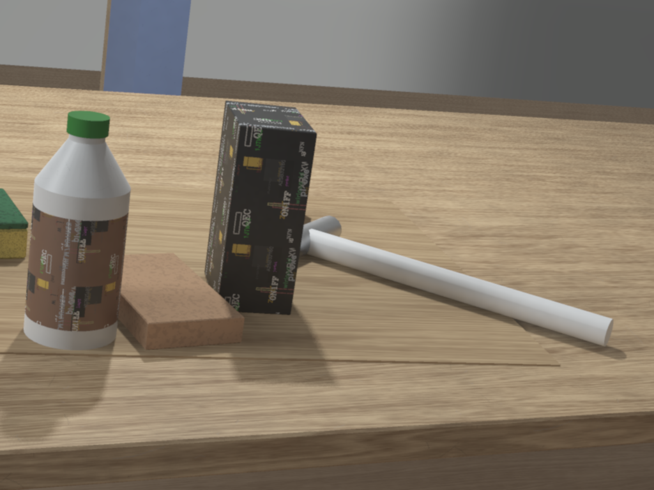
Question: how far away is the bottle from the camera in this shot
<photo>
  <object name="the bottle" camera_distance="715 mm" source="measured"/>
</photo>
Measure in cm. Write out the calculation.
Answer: Distance from the camera = 71.5 cm (as stated)
There's nothing to calculate: the depth is 71.5 cm.
